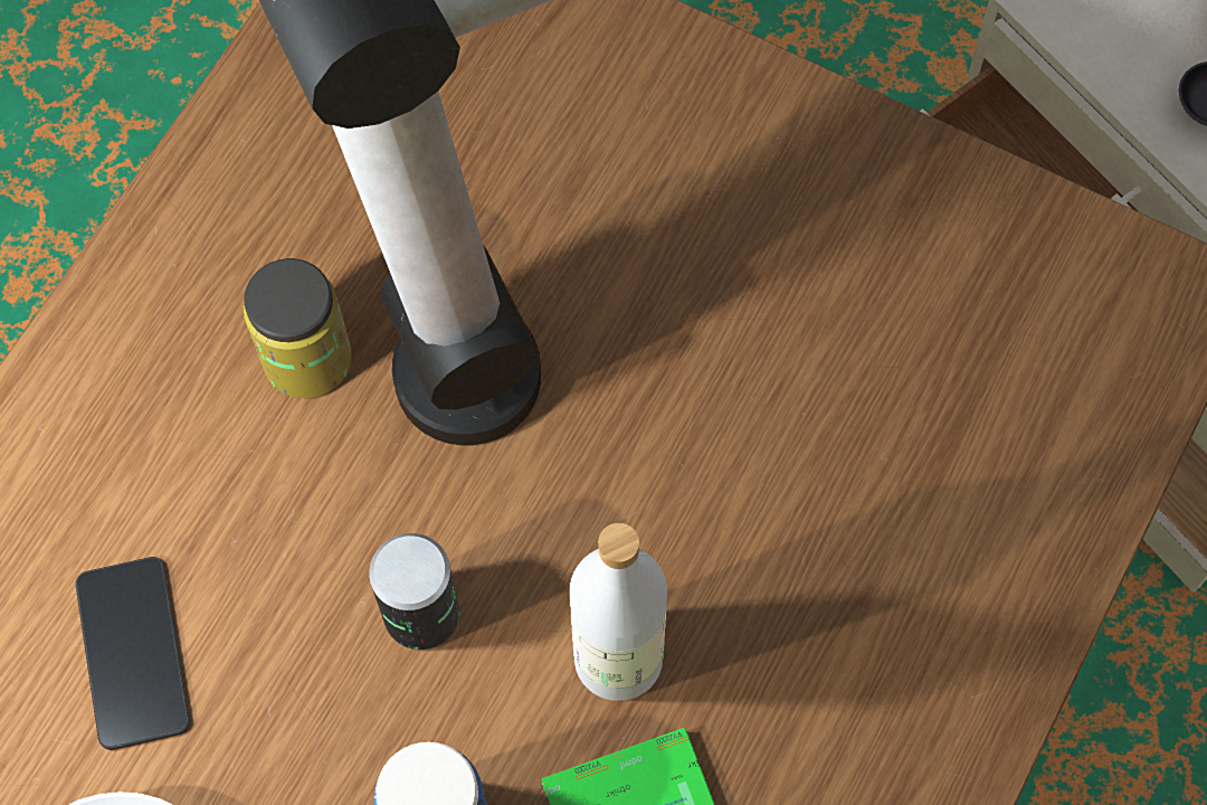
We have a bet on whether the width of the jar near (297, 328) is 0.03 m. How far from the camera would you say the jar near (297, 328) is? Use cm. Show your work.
Physical size ~ 7.9 cm
Opposite edges: (253, 342), (341, 313)
Size in the image = sqrt((341 - 253)**2 + (342 - 313)**2) = 93 px
Focal length ~ 2160 px
Distance = focal length * physical size / size in the image = 2160 * 7.9 / 93 = 183.5 cm
